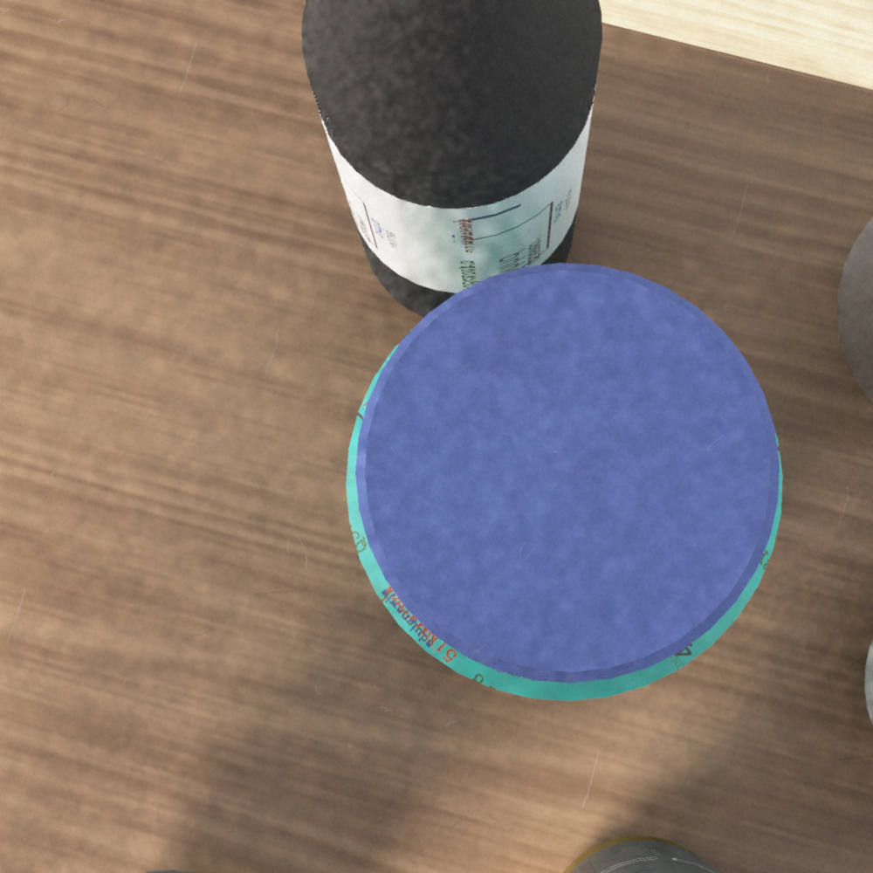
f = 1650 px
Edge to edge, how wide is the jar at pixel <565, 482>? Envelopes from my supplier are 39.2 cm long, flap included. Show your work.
Distance ≈ 32.2 cm
Endpoints: (412, 637), (720, 328)
Apparent size = √((720 - 412)² + (637 - 328)²) = 436 px
Actual size = distance · apparent size / focal length = 32.2 · 436 / 1650 = 8.5 cm
